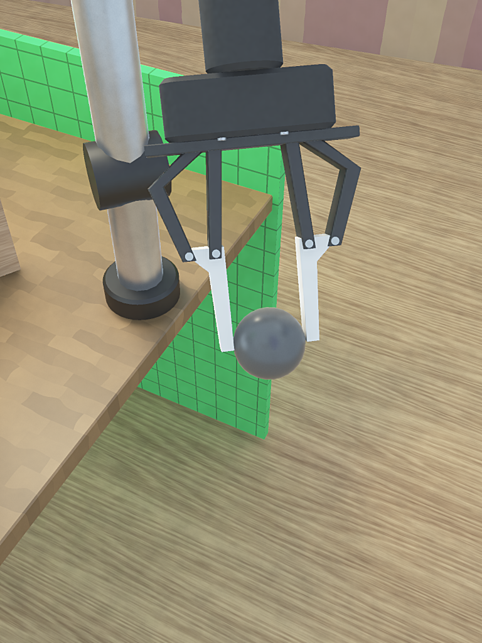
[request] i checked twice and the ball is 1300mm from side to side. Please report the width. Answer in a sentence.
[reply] Roughly 41mm. The 1300mm figure must have the wrong number or unit.
